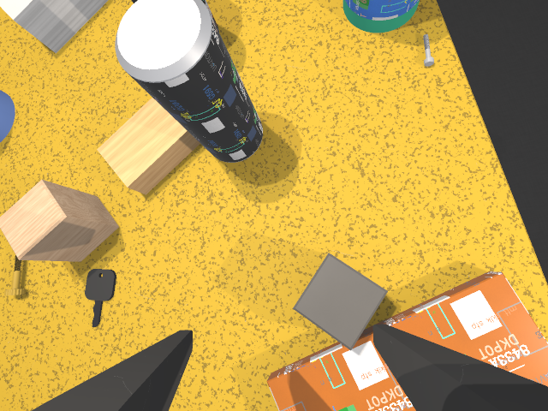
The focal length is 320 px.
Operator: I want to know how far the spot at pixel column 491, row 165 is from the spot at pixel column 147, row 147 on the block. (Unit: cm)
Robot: 27.7
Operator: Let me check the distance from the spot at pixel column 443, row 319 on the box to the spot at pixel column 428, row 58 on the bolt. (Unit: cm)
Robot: 20.5
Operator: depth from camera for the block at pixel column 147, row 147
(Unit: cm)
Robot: 26.9
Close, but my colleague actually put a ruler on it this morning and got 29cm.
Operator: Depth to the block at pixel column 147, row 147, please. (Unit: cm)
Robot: 29
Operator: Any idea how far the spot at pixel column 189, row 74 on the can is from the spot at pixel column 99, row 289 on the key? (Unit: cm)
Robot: 23.1
